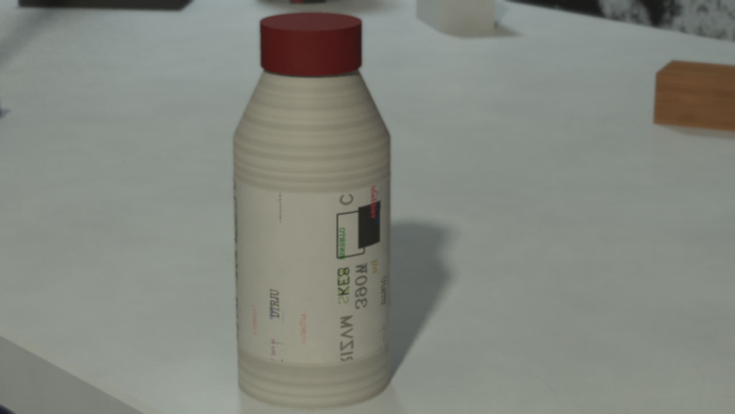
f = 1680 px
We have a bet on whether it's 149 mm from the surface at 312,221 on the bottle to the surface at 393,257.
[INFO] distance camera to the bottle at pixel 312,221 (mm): 483
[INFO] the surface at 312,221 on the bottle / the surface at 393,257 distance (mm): 157
